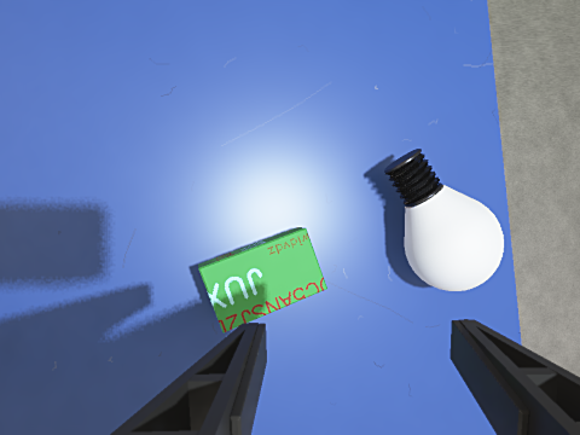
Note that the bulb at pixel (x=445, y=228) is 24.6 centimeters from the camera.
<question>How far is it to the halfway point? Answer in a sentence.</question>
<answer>It works out to 12.3 centimeters.</answer>
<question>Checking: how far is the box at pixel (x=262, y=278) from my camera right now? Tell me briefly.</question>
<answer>25.1 centimeters from the camera.</answer>
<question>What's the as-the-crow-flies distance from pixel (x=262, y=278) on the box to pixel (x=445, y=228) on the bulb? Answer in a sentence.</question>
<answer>I get 10.3 centimeters.</answer>
